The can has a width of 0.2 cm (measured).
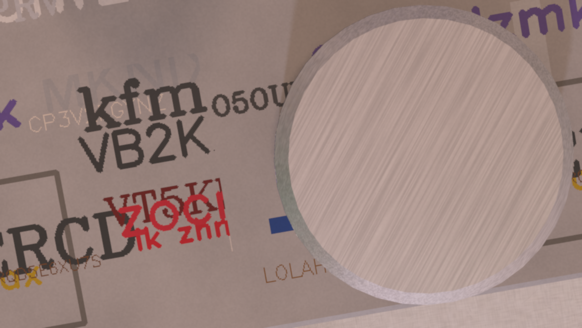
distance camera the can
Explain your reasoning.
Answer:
0.2 cm can't be right, so I'll go by the picture.
Real span ≈ 8.4 cm
Endpoints: (289, 222), (557, 87)
Apparent span = √((557 − 289)² + (222 − 87)²) = 300 px
Focal length ≈ 1060 px
Distance from the camera = focal length × real span / apparent span = 1060 × 8.4 / 300 = 29.7 cm
